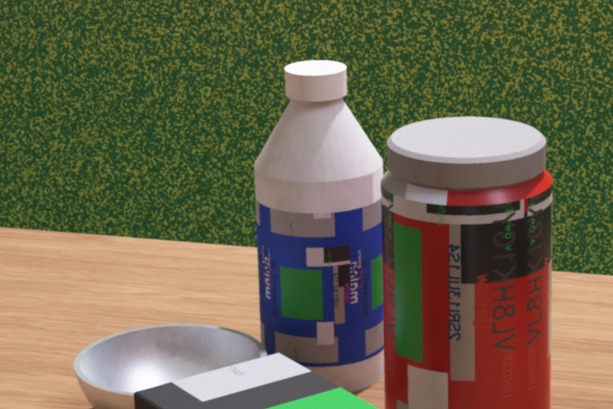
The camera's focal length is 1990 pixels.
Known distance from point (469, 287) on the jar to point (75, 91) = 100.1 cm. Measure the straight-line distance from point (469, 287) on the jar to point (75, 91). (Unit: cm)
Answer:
Based on your figure, 100.1 cm.
